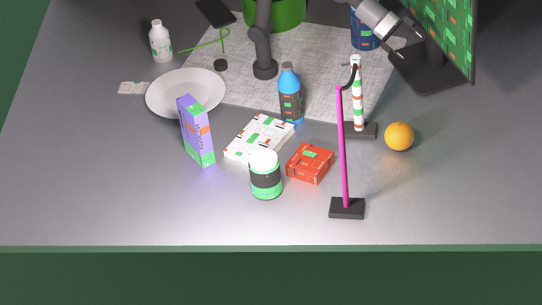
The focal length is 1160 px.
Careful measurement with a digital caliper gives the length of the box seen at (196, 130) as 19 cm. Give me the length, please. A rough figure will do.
19 cm
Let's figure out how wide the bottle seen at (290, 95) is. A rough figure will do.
~6 cm
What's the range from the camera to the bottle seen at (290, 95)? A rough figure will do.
~286 cm
